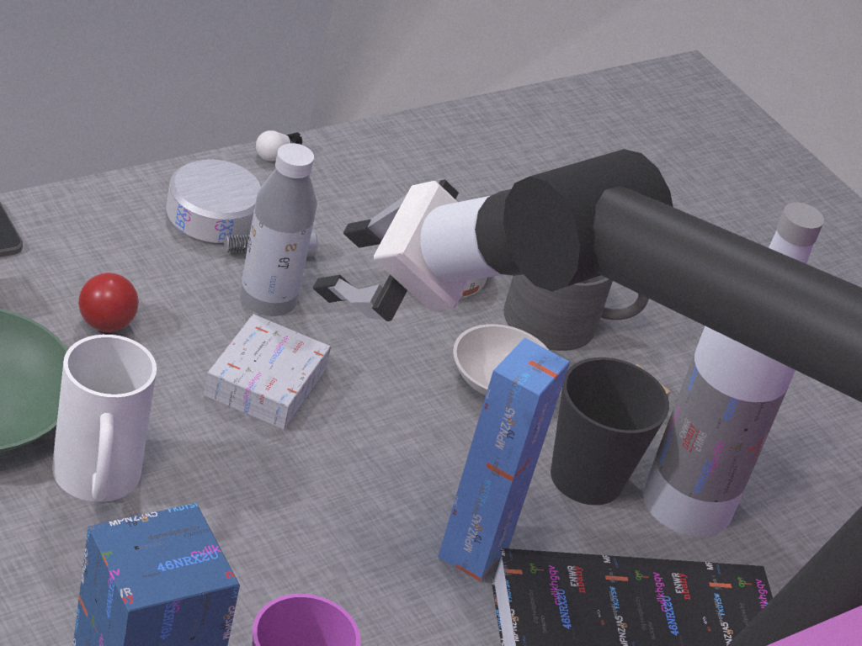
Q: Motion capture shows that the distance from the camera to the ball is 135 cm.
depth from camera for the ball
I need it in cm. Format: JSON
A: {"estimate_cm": 135}
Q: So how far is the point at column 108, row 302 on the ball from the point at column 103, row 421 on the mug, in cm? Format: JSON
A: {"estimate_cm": 17}
